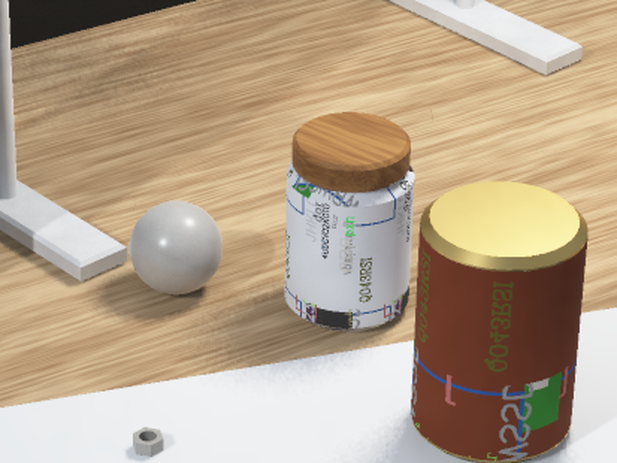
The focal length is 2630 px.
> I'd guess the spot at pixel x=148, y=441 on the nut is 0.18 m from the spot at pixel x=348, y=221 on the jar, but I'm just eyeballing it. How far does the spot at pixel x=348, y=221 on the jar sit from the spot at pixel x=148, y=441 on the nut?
0.146 m
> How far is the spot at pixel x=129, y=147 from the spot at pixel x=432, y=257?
0.331 m
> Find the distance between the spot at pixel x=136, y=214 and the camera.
1.377 m
